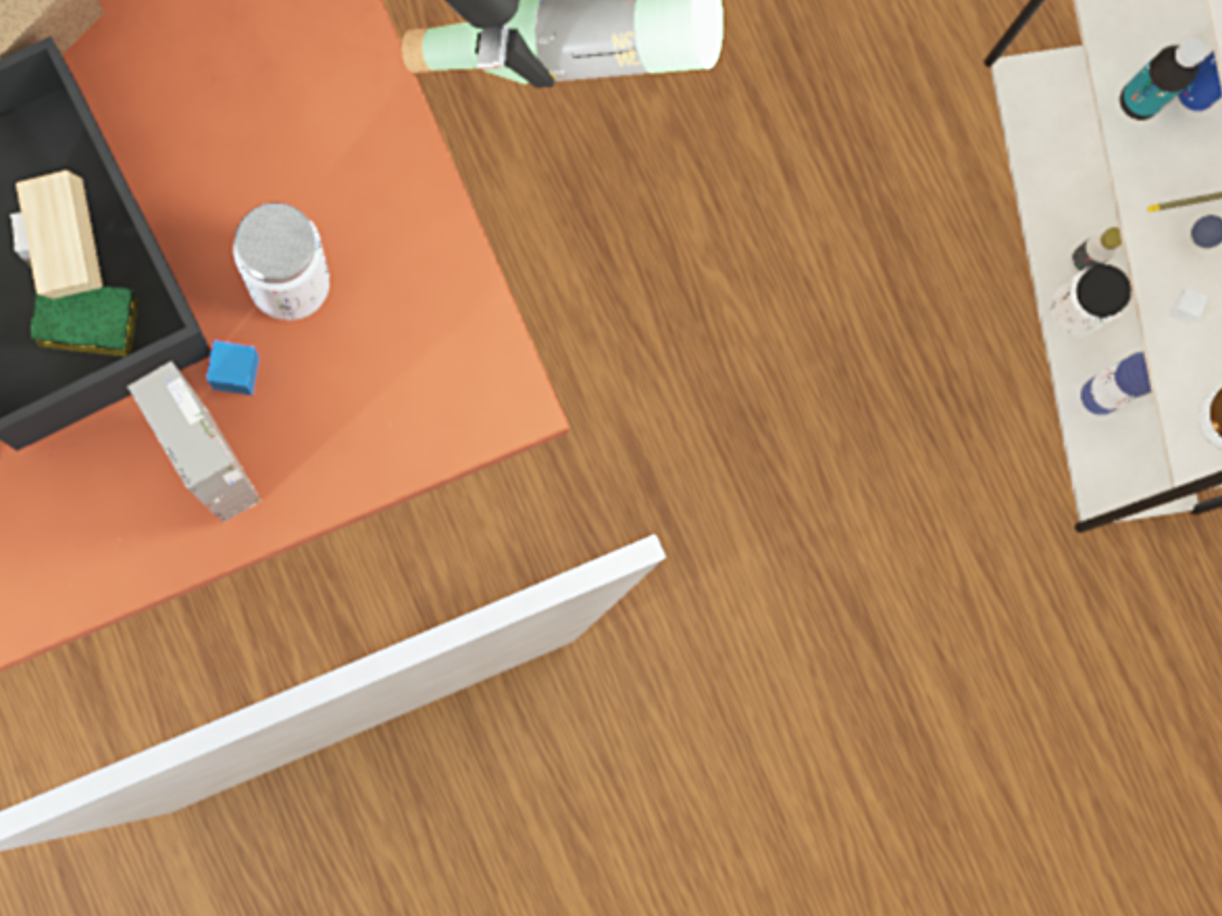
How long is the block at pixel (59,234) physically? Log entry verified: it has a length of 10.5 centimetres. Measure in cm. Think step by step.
Actual size ~ 10.5 cm (given)
No estimate is needed, so the answer is 10.5 cm.
